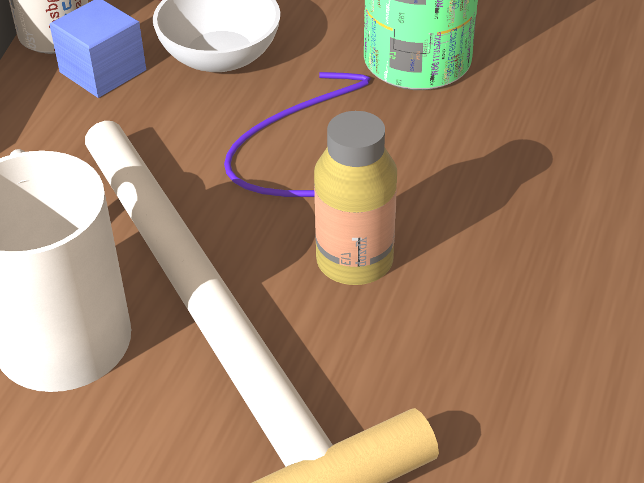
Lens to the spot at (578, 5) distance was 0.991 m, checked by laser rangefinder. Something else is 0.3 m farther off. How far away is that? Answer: 1.291 m.
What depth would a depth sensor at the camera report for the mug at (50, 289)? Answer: 0.646 m.
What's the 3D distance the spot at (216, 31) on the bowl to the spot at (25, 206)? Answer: 0.313 m.
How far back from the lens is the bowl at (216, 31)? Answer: 0.963 m.
